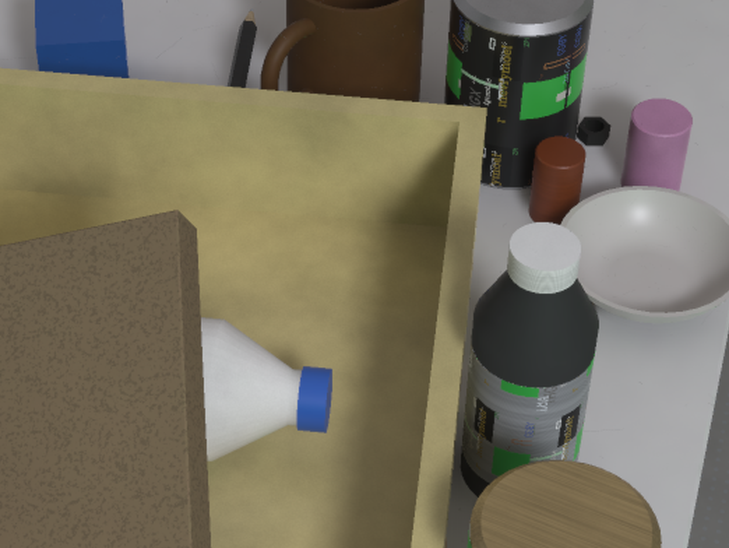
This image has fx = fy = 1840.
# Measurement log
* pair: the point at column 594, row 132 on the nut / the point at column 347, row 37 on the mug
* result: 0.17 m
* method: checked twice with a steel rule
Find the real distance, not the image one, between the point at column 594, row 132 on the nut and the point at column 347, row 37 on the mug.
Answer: 0.17 m
